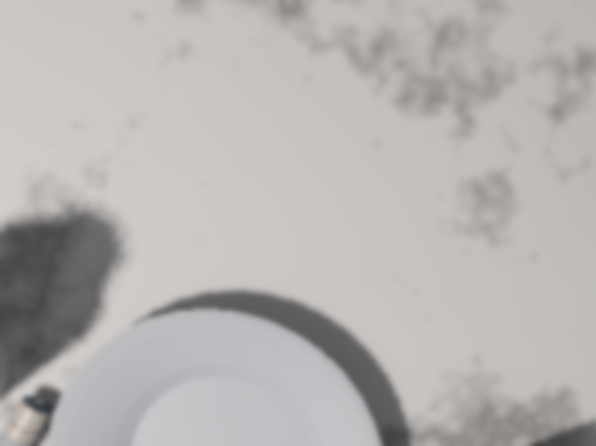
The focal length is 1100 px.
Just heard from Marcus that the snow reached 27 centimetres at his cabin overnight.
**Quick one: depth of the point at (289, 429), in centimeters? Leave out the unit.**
48.8

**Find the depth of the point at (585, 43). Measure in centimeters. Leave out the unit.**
43.8

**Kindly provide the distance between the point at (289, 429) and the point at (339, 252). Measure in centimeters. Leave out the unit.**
8.2

